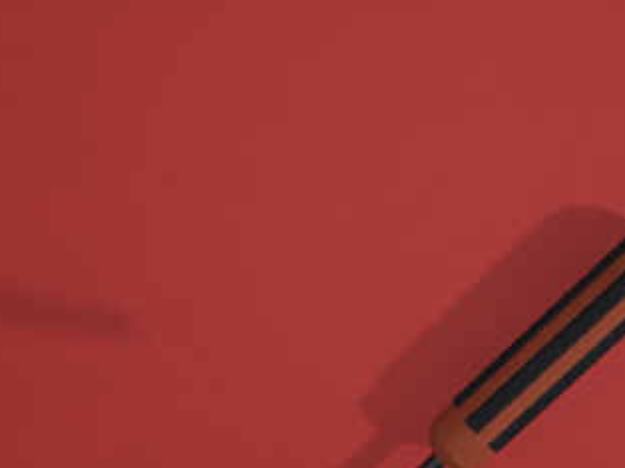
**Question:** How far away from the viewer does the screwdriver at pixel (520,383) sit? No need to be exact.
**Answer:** 16 cm.

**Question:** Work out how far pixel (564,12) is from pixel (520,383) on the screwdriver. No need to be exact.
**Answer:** 8 cm.

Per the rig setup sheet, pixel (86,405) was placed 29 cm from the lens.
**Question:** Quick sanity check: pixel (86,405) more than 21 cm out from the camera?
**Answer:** Yep.

